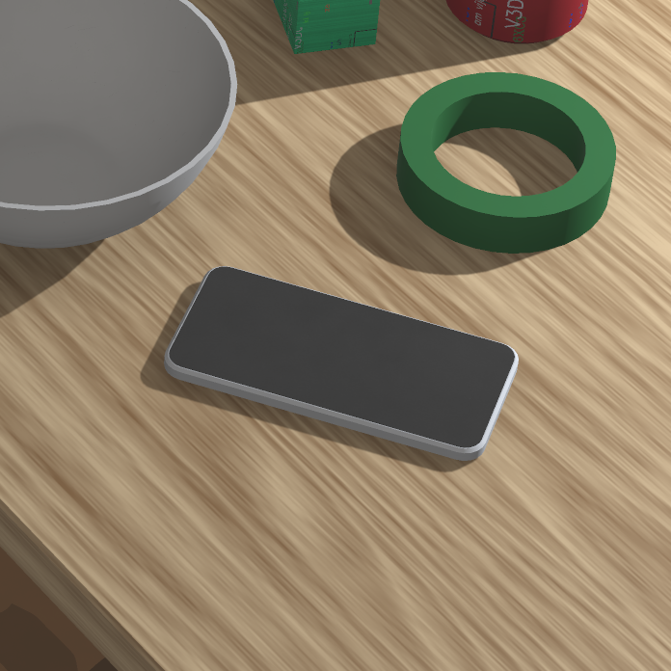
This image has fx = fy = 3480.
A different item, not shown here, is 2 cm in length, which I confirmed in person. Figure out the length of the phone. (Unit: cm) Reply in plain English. I'd say 15 cm.
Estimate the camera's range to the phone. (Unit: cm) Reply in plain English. Approximately 161 cm.
